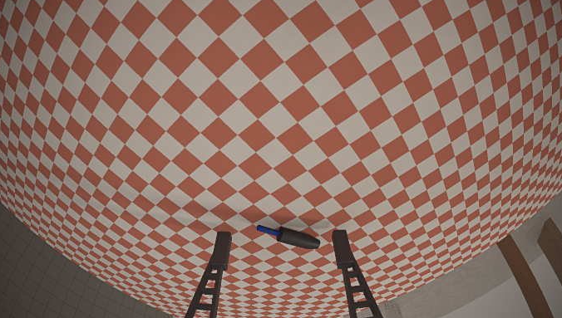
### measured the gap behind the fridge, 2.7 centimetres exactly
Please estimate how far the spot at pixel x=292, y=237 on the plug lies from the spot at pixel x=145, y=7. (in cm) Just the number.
13.2

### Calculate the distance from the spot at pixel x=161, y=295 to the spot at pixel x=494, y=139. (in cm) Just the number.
31

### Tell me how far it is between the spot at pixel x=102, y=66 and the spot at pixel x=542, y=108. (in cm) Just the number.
24.5

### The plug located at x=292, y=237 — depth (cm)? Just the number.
13.4

